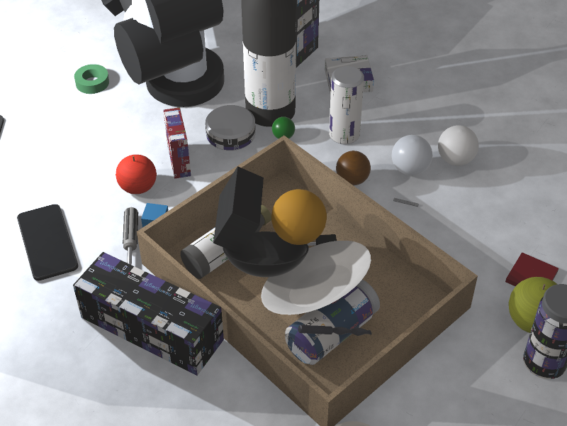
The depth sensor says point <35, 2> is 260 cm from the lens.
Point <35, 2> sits 260 cm from the camera.
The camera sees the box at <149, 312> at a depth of 179 cm.
